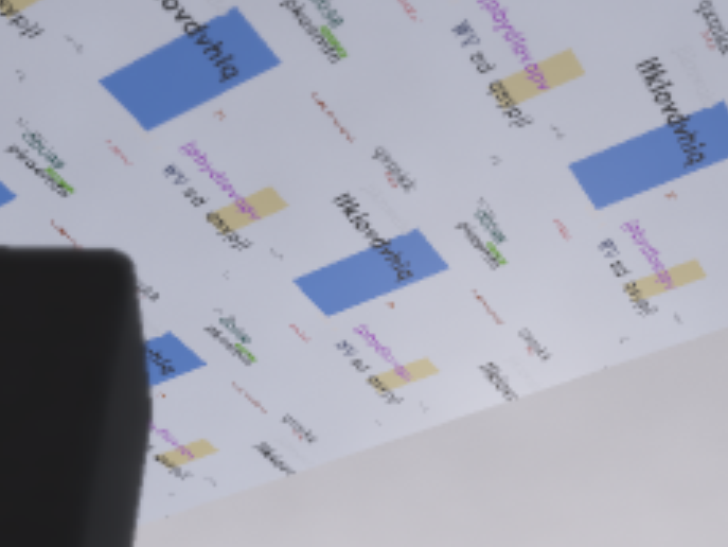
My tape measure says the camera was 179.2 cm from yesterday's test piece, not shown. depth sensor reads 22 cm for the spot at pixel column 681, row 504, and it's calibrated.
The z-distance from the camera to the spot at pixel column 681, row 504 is 22 cm.
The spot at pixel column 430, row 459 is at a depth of 20.8 cm.
